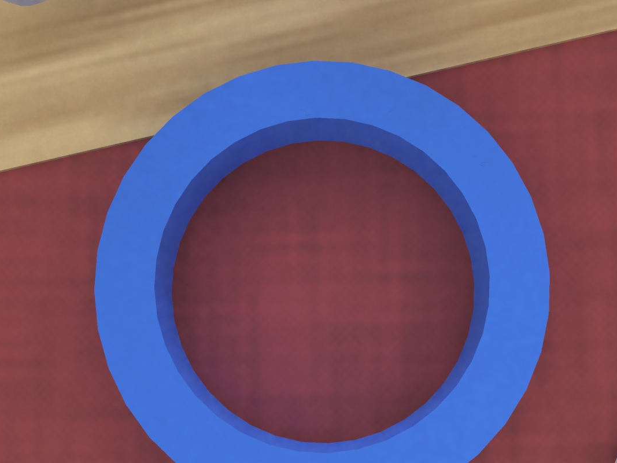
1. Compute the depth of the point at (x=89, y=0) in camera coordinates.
The point at (x=89, y=0) is at a depth of 25.4 cm.
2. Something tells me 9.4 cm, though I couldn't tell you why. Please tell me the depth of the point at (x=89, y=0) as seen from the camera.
The z-distance from the camera to the point at (x=89, y=0) is 25.4 cm.
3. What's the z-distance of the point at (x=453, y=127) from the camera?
The point at (x=453, y=127) is at a depth of 22.3 cm.
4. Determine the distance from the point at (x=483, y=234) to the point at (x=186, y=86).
The vector from the point at (x=483, y=234) to the point at (x=186, y=86) has a length of 8.6 cm.
